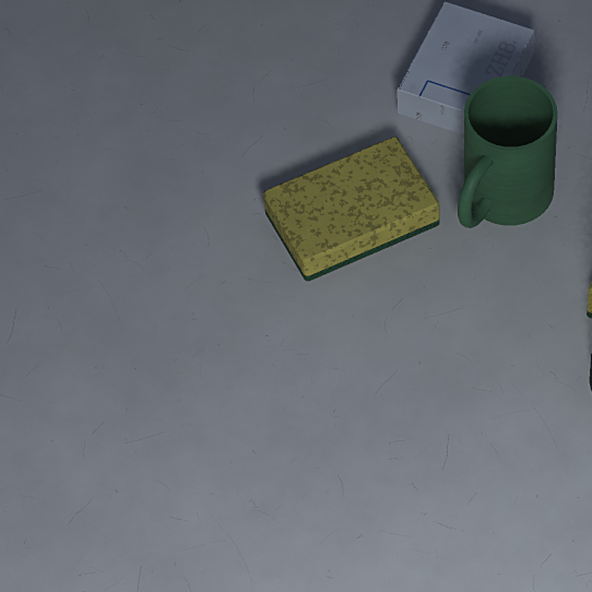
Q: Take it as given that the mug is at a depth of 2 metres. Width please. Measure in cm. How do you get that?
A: Distance = 200.0 cm (from the question)
Endpoints: (465, 150), (555, 156)
Size in the image = √((555 − 465)² + (156 − 150)²) = 90 px
Focal length ≈ 2560 px
Real size = distance × size in the image ÷ focal length = 200.0 × 90 ÷ 2560 = 7.0 cm
